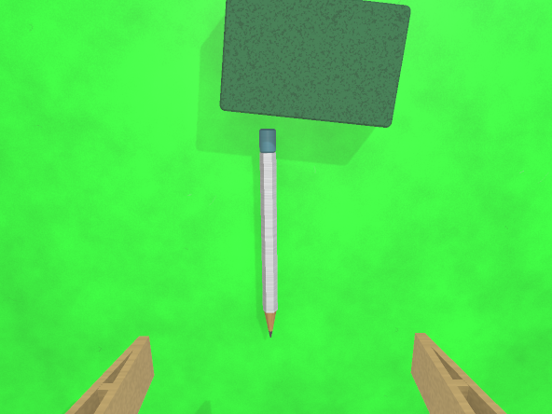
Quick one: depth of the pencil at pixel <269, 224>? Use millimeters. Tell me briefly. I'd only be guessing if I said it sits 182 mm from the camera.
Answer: Estimated at 237 mm.
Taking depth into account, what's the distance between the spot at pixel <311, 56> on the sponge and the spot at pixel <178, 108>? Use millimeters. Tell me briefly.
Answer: Estimated: 90 mm.
